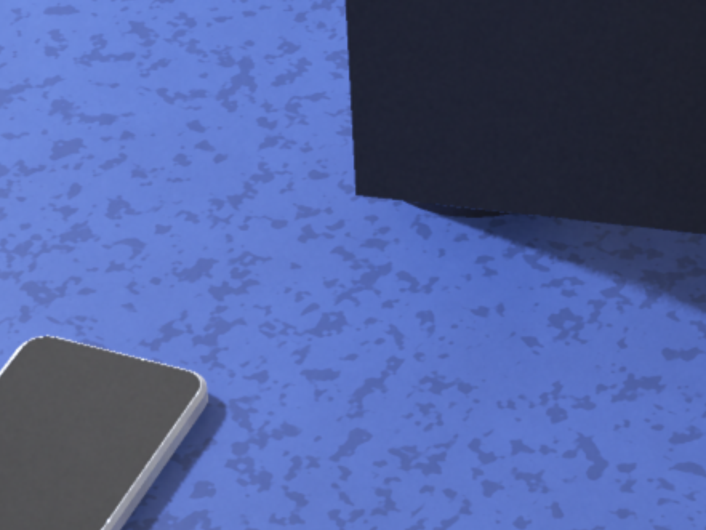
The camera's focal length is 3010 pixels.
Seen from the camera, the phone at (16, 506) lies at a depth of 38 inches.
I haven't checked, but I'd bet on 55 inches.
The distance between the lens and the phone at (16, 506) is 38 inches.
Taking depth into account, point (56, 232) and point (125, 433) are 5 inches apart.
